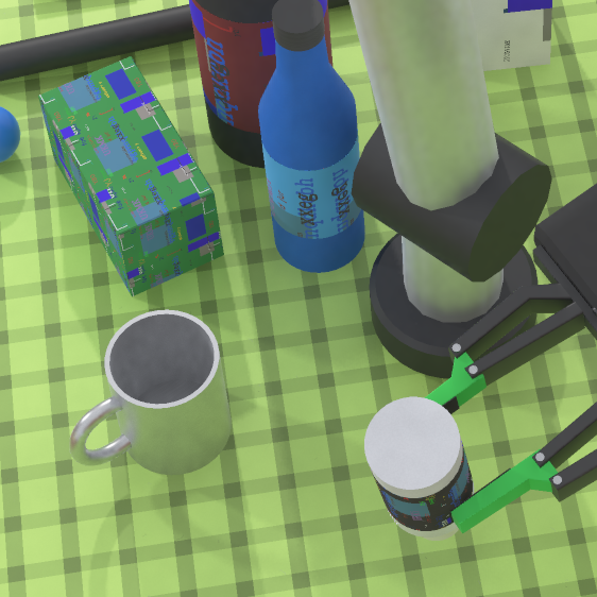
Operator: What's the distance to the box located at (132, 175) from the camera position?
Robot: 1.51 metres
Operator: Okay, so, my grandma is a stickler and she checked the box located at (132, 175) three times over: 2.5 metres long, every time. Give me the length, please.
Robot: That 2.5 metres doesn't fit this picture. I'd estimate 0.14 metres.
